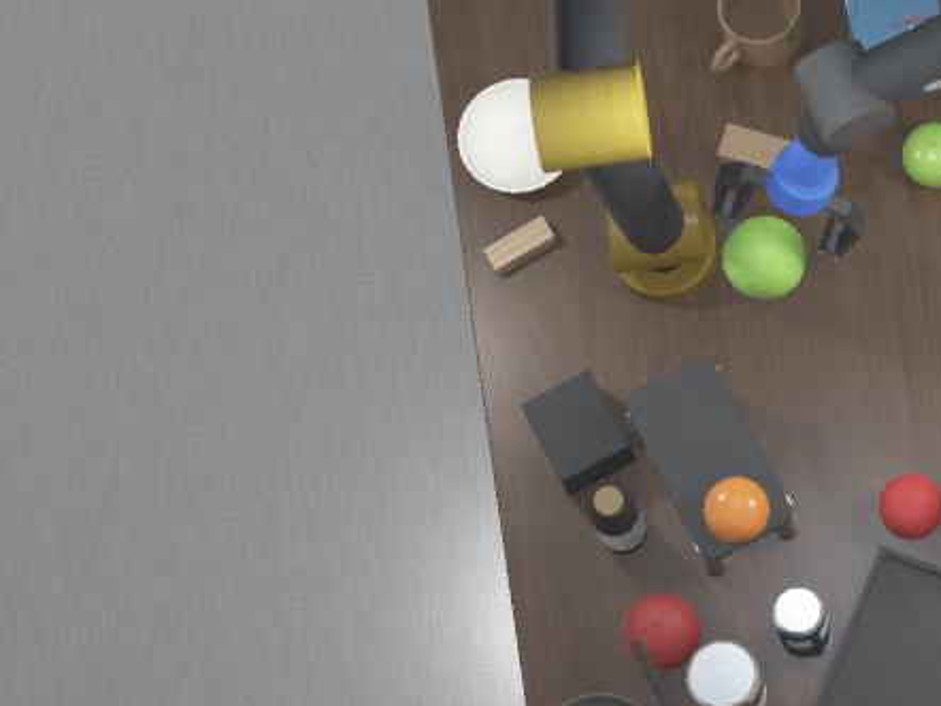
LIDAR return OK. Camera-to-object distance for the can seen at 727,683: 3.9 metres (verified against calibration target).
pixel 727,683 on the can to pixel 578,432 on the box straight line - 0.3 metres
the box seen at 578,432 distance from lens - 4 metres
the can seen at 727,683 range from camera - 3.9 metres
